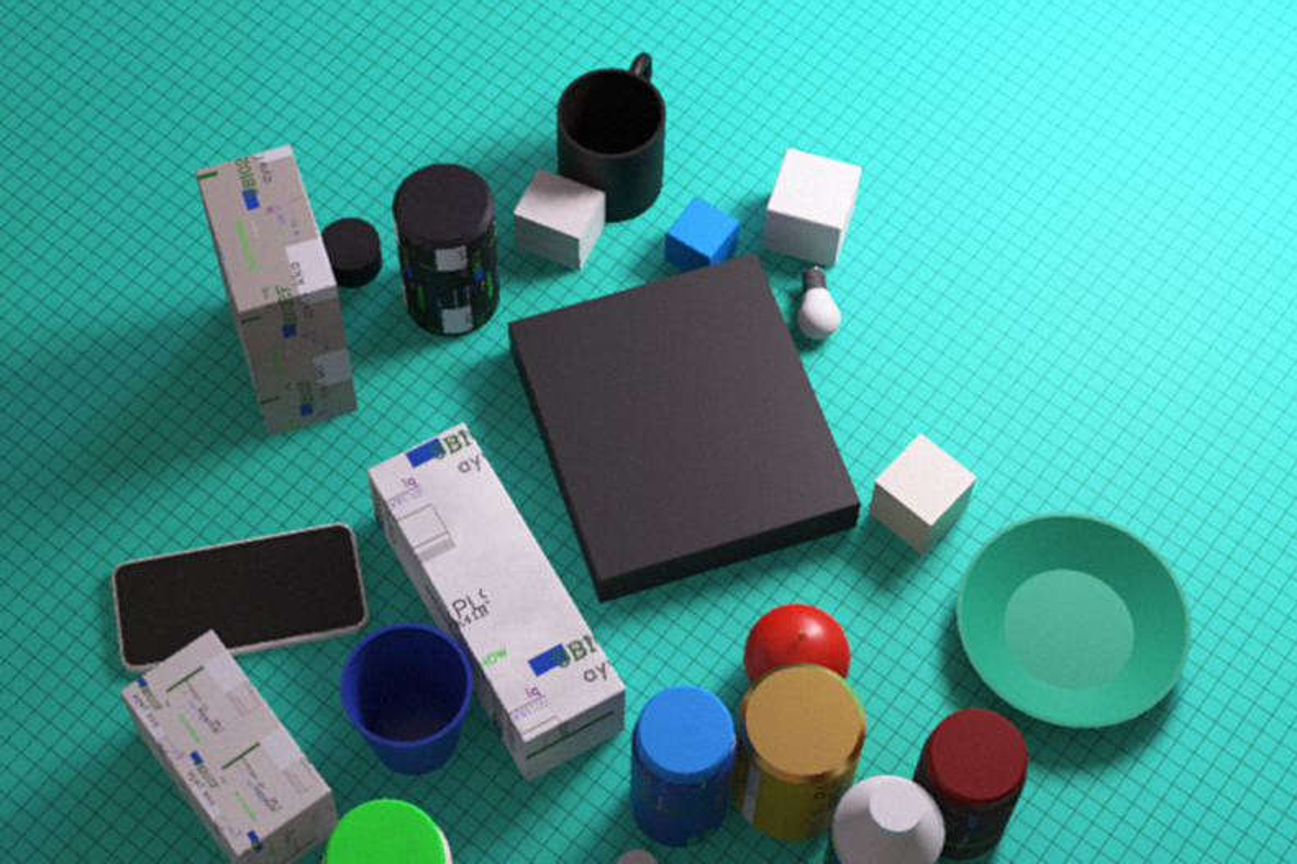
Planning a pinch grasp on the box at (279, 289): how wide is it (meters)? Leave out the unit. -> 0.06
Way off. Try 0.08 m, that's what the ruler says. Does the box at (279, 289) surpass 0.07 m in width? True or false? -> True.
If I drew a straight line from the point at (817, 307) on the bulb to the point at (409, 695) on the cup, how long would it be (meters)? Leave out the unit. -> 0.47
